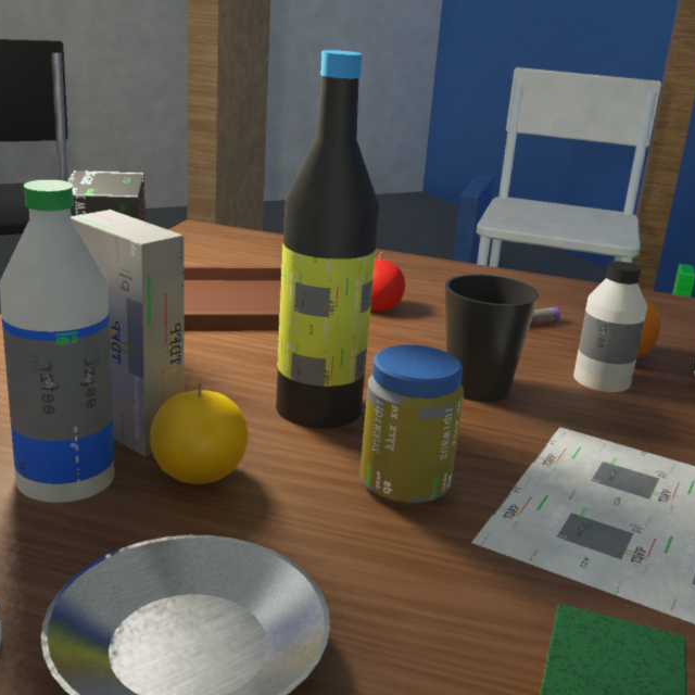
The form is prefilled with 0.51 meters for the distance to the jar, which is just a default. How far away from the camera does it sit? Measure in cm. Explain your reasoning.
Actual size ≈ 6.6 cm
Endpoints: (365, 418), (457, 430)
Apparent size = √((457 - 365)² + (430 - 418)²) = 93 px
Focal length ≈ 900 px
Depth = focal length · actual size / apparent size = 900 · 6.6 / 93 = 63.9 cm
